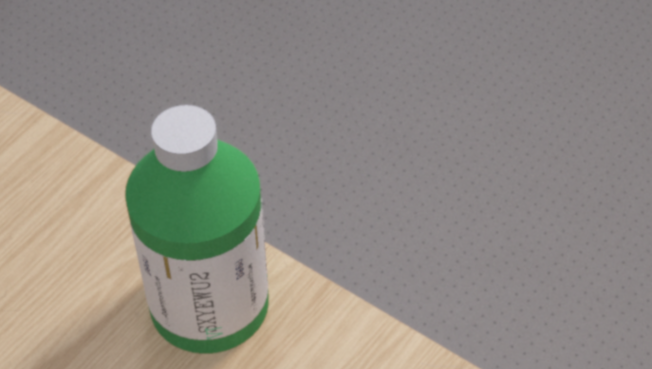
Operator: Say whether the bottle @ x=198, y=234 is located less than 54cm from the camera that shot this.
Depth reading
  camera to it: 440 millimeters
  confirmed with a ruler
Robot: Yes
